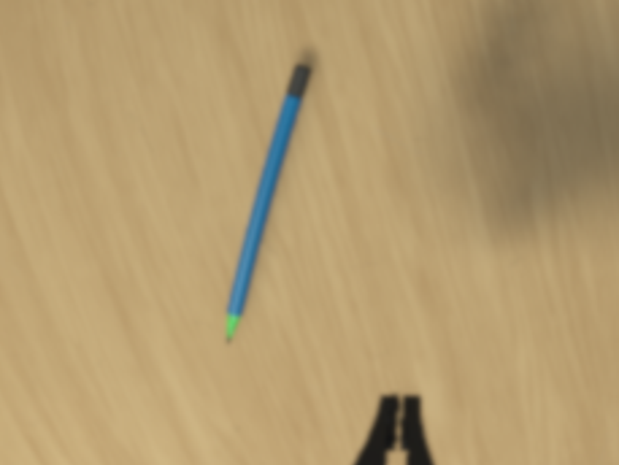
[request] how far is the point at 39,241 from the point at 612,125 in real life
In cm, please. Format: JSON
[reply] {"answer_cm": 27.6}
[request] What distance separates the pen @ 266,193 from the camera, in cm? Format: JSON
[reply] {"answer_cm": 25.5}
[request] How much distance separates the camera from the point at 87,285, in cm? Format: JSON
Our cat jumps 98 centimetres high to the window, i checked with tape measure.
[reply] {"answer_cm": 29.3}
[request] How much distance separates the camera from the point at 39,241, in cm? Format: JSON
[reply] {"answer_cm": 29.3}
